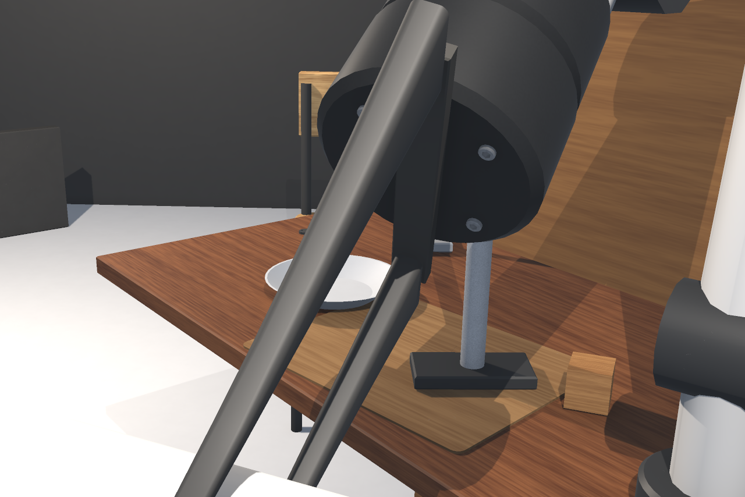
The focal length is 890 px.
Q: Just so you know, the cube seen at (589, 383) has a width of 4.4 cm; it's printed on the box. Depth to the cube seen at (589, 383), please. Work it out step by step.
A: True size = 4.4 cm (given)
Opposite edges: (566, 379), (612, 386)
Size in pixels = √((612 − 566)² + (386 − 379)²) = 47 px
Distance from the camera = focal length × true size ÷ size in pixels = 890 × 4.4 ÷ 47 = 83.3 cm
